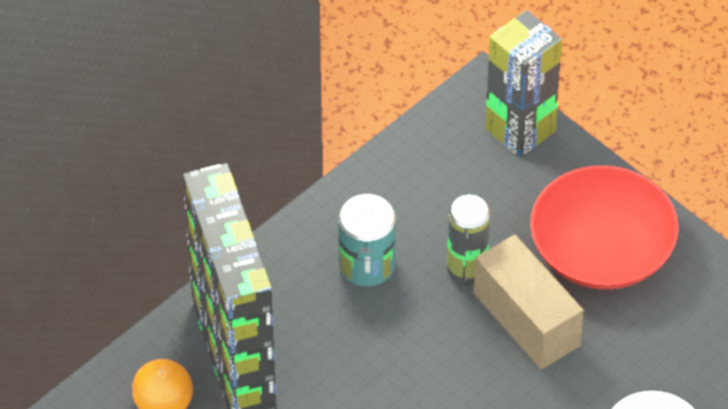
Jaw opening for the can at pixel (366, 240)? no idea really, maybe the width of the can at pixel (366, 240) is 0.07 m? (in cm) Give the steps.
Depth ~ 438.1 cm
Edge pixels: (339, 240), (394, 240)
Size in pixels = 394 - 339 = 55 px
Focal length ~ 3400 px
True size = depth * size in pixels / focal length = 438.1 * 55 / 3400 = 7.1 cm
